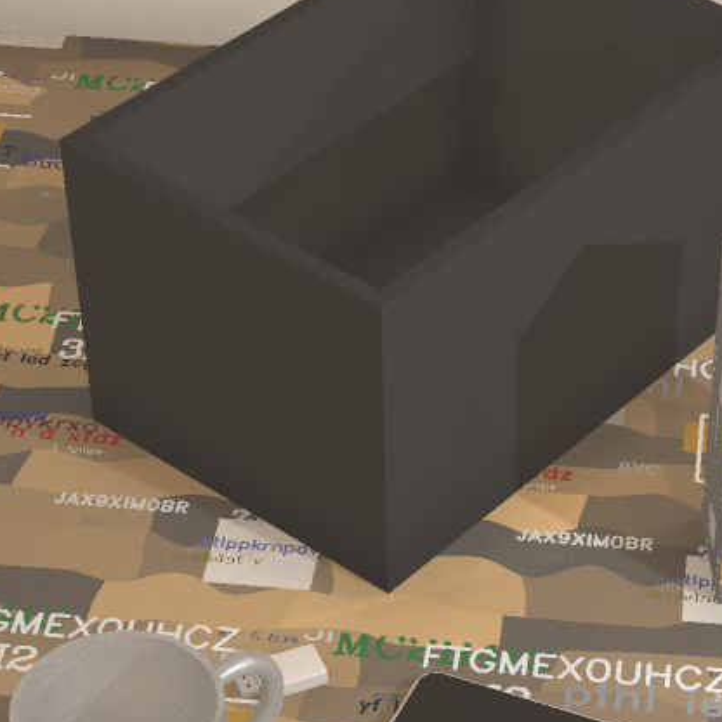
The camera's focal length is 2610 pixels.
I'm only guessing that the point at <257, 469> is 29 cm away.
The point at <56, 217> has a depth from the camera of 148 cm.
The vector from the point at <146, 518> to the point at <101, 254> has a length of 13 cm.
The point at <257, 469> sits 126 cm from the camera.
